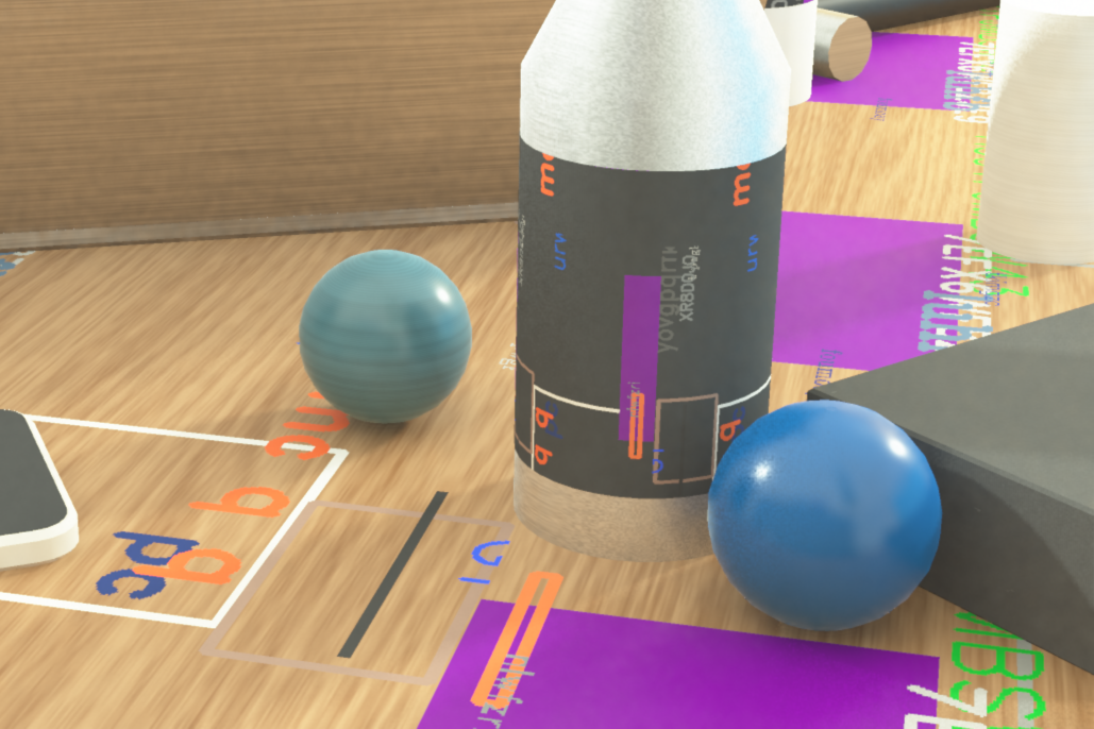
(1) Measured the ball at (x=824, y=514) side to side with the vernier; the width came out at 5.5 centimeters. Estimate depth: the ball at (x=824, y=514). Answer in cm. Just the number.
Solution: 46.9
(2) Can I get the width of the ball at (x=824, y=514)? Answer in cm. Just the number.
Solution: 5.5
